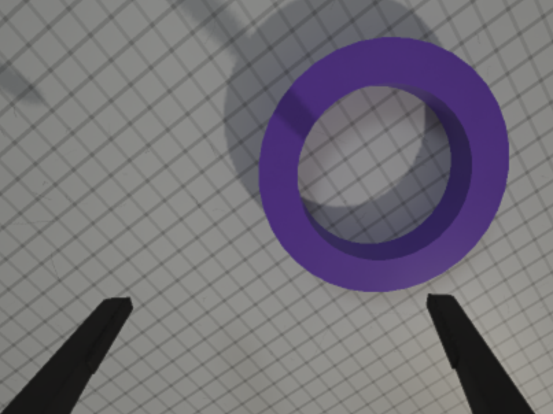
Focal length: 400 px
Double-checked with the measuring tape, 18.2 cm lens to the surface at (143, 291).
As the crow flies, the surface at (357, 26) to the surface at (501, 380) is 13 cm.
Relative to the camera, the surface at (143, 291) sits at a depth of 18.2 cm.
